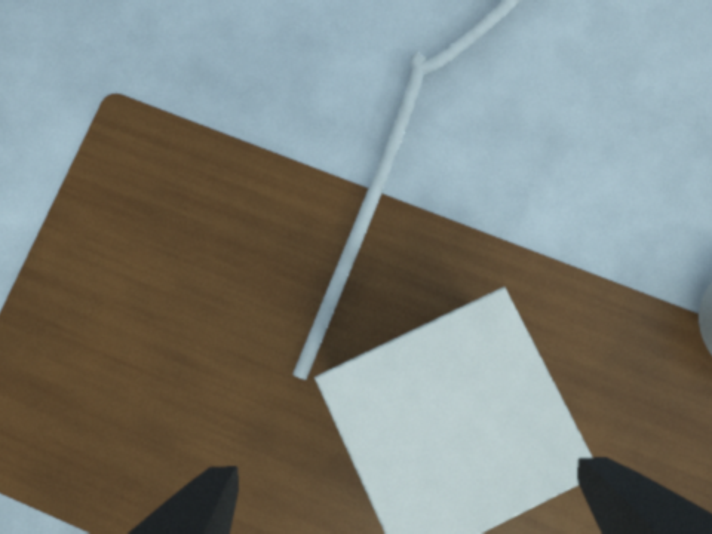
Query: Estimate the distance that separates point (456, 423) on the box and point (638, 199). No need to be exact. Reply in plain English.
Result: The distance from point (456, 423) on the box to point (638, 199) is 16 cm.
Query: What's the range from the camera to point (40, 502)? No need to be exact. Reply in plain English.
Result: The depth of point (40, 502) is 27 cm.
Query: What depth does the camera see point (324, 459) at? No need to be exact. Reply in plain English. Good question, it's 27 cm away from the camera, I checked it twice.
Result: The camera sees point (324, 459) at a depth of 27 cm.
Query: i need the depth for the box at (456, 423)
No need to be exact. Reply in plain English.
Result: The distance between the lens and the box at (456, 423) is 21 cm.
